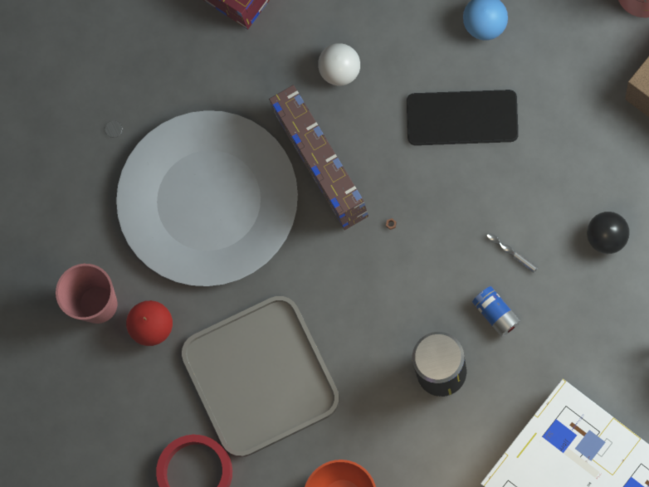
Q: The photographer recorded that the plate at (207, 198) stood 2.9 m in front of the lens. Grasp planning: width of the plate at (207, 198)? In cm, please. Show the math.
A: Depth ~ 290.0 cm, as given
Endpoints: (143, 262), (270, 134)
Apparent span = sqrt((270 - 143)**2 + (262 - 134)**2) = 180 px
Focal length ~ 2050 px
Real span = depth * apparent span / focal length = 290.0 * 180 / 2050 = 25.5 cm
